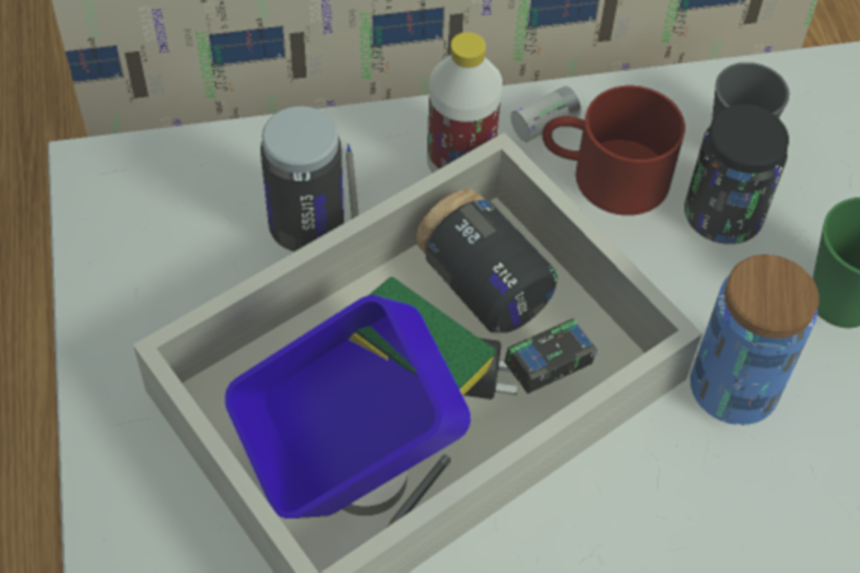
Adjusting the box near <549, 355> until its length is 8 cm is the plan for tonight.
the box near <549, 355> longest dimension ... 7 cm
